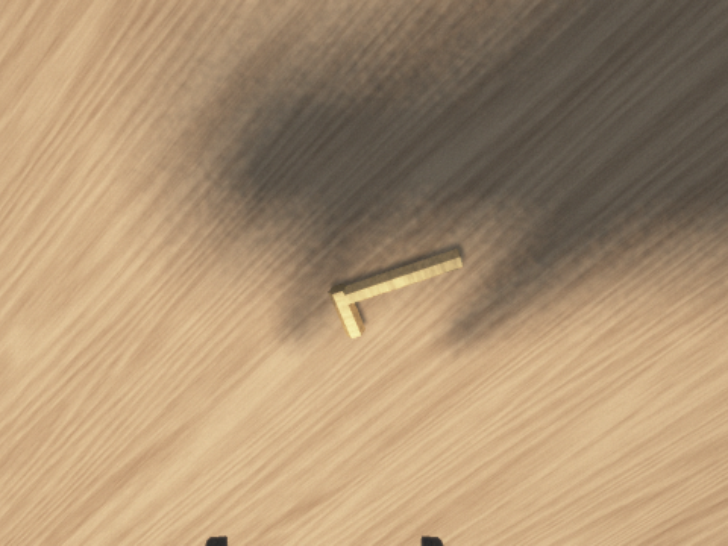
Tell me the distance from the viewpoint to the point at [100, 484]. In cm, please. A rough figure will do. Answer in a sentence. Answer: The camera sees the point at [100, 484] at a depth of 18 cm.
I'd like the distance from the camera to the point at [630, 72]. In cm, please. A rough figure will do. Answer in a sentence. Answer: The camera sees the point at [630, 72] at a depth of 13 cm.
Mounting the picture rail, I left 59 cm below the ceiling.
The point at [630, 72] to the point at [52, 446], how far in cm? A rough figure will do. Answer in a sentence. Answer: The direct distance between the point at [630, 72] and the point at [52, 446] works out to 19 cm.
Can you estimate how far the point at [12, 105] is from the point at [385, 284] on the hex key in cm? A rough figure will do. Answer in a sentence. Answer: Taking depth into account, the point at [385, 284] on the hex key and the point at [12, 105] are 10 cm apart.
